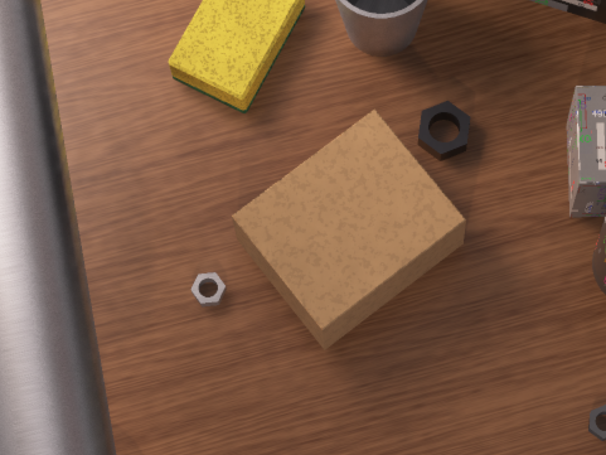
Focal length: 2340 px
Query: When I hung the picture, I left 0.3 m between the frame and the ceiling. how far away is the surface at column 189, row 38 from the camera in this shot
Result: Estimated at 1.5 m.
